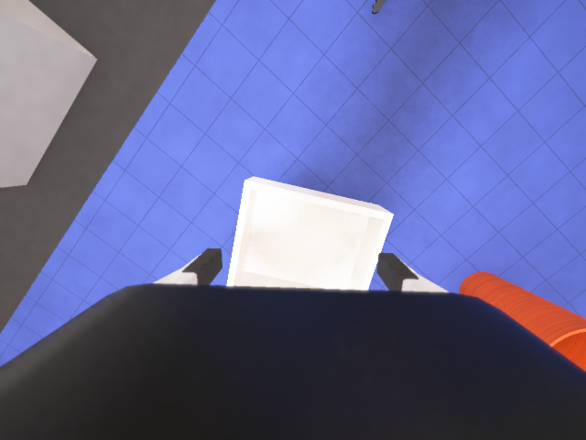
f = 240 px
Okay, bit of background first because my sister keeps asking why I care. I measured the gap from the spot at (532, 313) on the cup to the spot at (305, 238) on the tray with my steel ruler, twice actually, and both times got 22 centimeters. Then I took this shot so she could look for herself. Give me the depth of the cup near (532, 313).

21 centimeters

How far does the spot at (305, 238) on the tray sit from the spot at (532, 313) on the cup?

22 centimeters

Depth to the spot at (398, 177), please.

27 centimeters

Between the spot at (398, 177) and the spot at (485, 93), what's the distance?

12 centimeters

